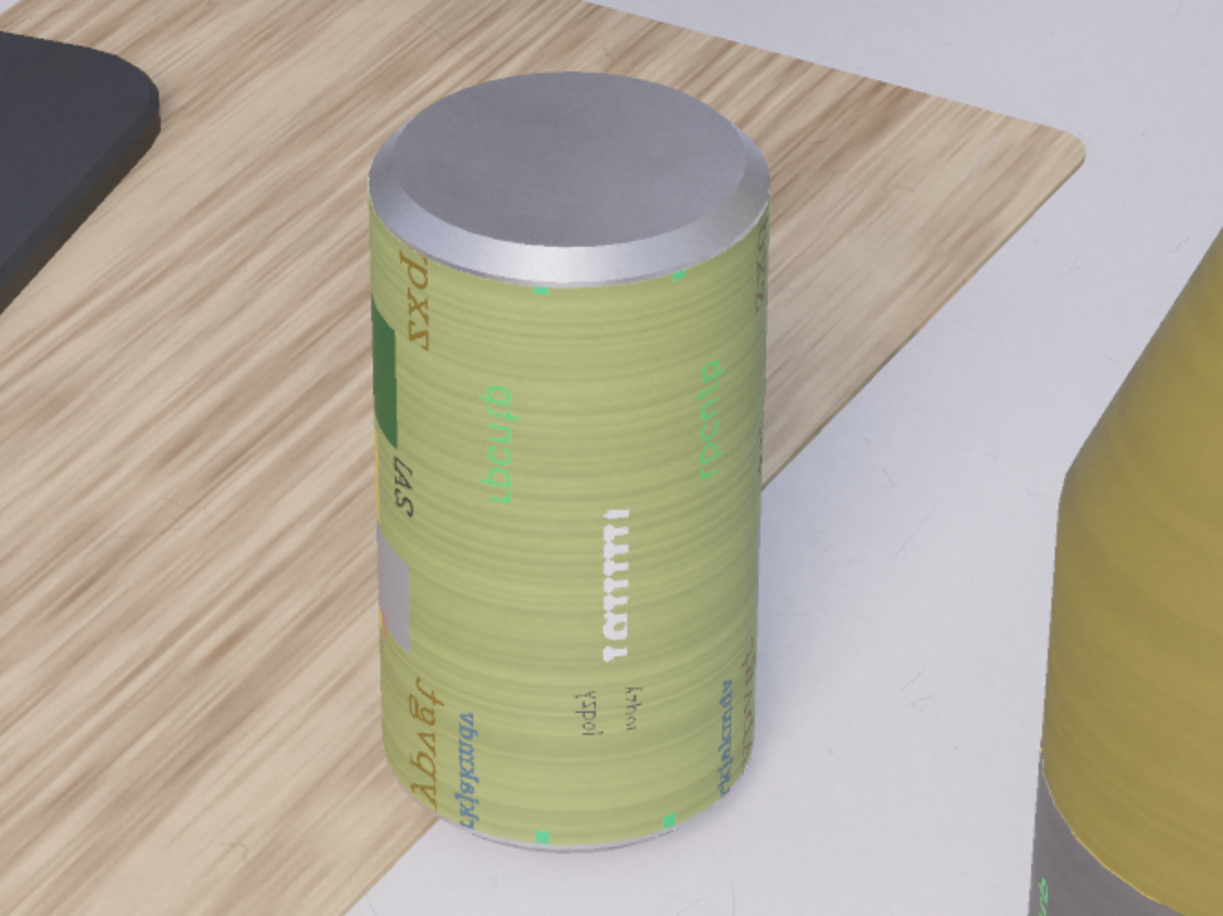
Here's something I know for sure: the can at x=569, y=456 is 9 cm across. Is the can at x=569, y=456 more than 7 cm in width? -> yes
